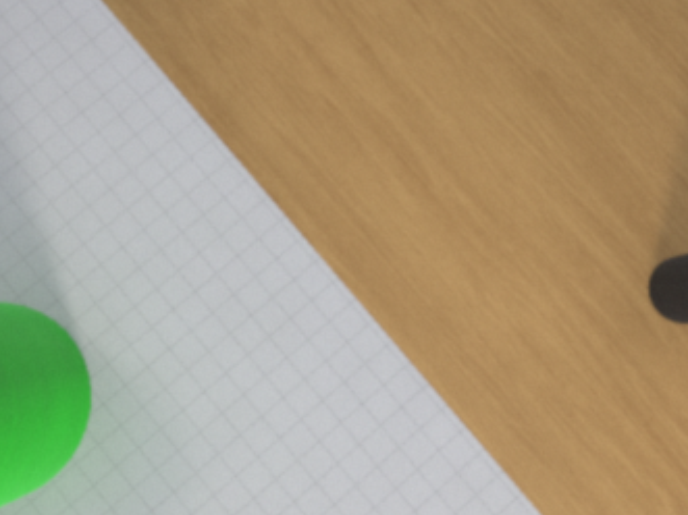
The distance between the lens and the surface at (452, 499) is 296 mm.
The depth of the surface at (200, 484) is 301 mm.
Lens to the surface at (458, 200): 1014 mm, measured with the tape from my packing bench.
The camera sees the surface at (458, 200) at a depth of 1014 mm.
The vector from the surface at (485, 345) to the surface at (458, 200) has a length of 211 mm.
